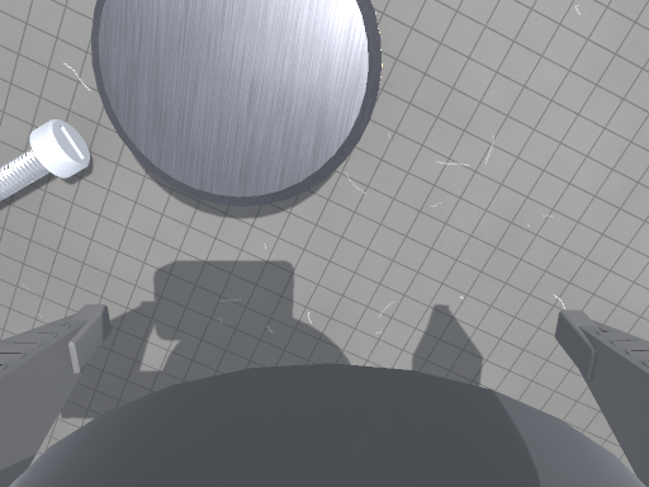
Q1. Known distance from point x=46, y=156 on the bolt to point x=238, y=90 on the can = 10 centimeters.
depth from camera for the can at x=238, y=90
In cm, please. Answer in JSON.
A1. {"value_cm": 19.9}

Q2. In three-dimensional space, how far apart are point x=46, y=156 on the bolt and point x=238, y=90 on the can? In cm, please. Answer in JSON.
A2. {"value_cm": 10}

